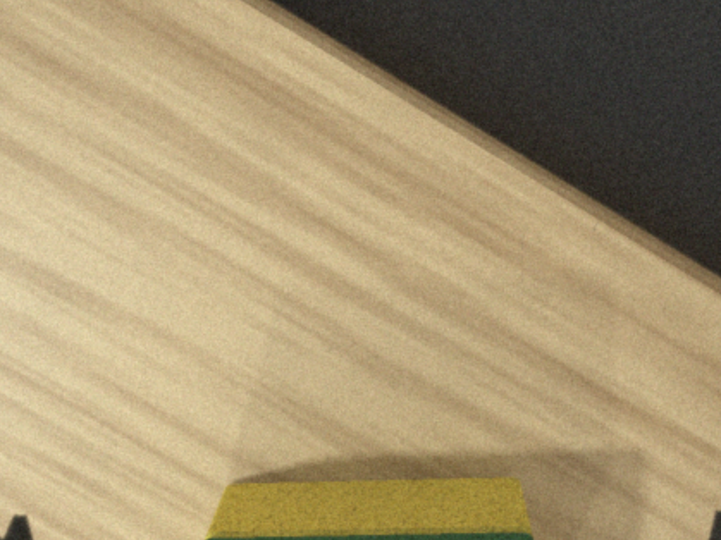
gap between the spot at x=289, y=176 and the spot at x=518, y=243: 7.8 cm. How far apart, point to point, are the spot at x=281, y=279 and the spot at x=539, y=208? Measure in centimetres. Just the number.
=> 8.8
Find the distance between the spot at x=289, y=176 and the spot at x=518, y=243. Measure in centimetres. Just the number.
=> 7.8
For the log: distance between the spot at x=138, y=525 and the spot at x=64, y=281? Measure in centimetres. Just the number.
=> 9.6
